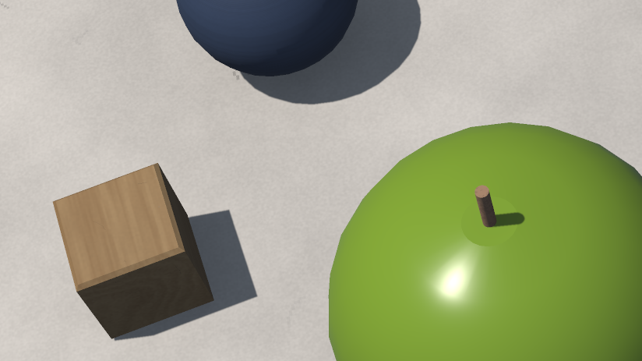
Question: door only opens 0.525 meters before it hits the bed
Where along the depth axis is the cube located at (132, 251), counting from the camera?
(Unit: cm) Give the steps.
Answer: Real span: about 2.9 cm
Edge pixels: (71, 274), (192, 229)
Apparent span = sqrt((192 - 71)^2 + (274 - 229)^2) = 129 px
Focal length: about 1680 px
Distance = focal length * real span / apparent span = 1680 * 2.9 / 129 = 37.8 cm
